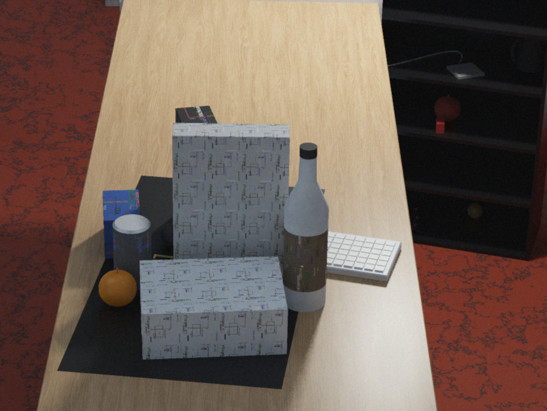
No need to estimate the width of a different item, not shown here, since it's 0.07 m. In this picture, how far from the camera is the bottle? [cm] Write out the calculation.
True span ≈ 7.4 cm
Edge pixels: (283, 226), (327, 228)
Apparent span = √((327 − 283)² + (228 − 226)²) = 44 px
Focal length ≈ 1700 px
Distance = focal length × true span ÷ apparent span = 1700 × 7.4 ÷ 44 = 285.9 cm
